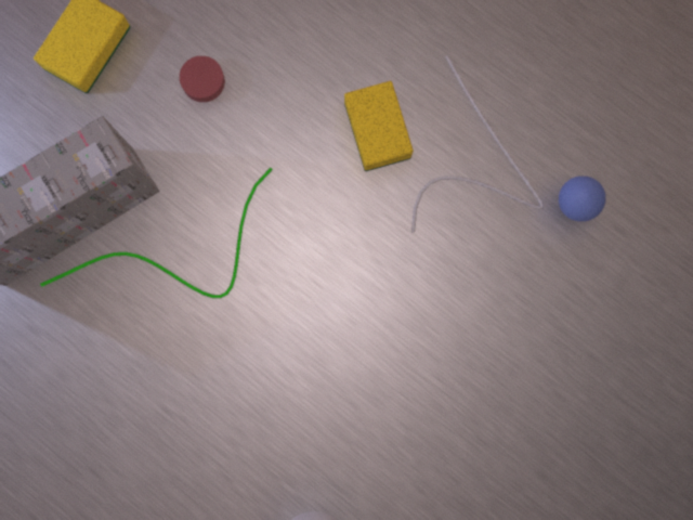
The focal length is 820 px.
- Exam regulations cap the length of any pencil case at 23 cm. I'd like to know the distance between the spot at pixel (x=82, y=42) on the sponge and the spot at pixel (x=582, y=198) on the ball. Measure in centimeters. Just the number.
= 64.6
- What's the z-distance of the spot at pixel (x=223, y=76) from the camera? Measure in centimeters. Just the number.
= 105.1
